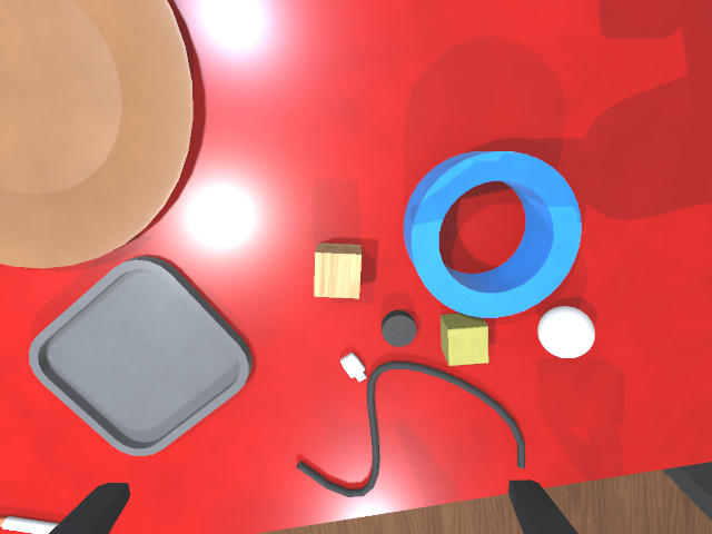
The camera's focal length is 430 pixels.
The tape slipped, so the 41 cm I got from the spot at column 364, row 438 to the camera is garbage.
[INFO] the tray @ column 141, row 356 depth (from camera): 35.4 cm
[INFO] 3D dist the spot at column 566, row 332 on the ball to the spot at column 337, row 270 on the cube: 17.3 cm
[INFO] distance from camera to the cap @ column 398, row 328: 33.9 cm
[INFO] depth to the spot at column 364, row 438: 37.9 cm
